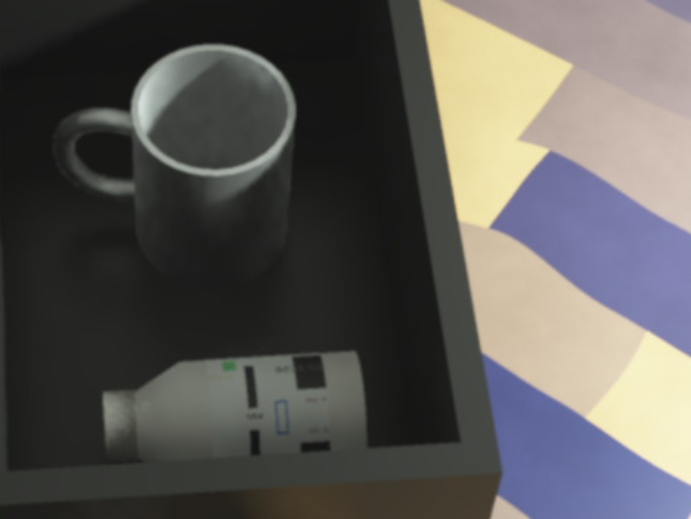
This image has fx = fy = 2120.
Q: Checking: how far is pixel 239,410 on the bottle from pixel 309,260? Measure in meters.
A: 0.121
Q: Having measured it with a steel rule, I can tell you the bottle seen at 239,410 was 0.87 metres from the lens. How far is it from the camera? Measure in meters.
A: 0.87
